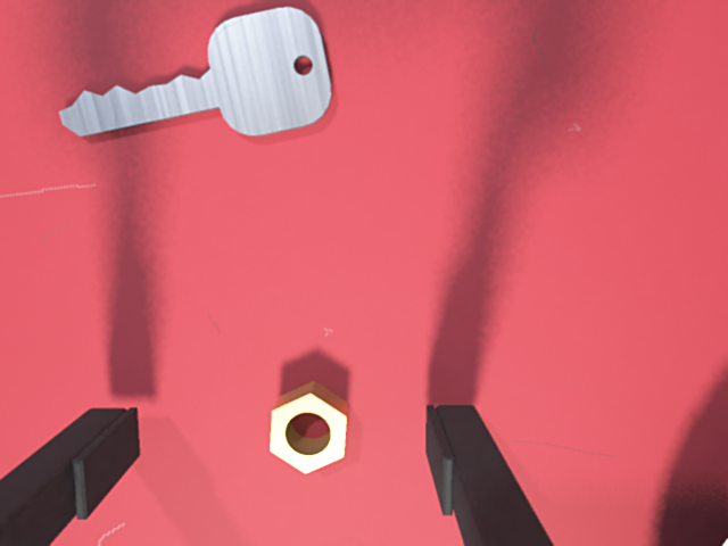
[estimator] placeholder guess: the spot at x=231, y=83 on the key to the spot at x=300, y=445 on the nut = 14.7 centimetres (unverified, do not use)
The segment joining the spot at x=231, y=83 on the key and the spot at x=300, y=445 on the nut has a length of 8 centimetres.
